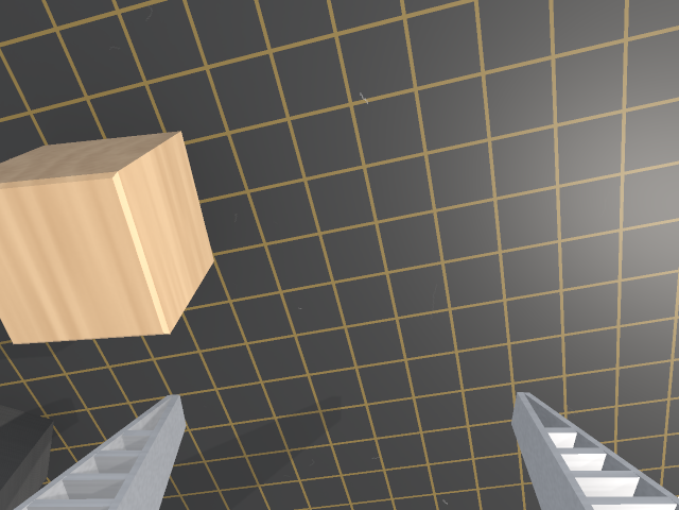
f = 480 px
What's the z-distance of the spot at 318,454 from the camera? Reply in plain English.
Seen from the camera, the spot at 318,454 lies at a depth of 20.7 cm.
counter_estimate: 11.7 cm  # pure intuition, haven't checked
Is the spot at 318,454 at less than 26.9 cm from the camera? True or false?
true
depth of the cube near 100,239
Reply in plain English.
The z-distance from the camera to the cube near 100,239 is 11.5 cm.
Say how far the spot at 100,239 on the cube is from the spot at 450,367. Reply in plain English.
Measured point to point, the spot at 100,239 on the cube and the spot at 450,367 are 13 cm apart.
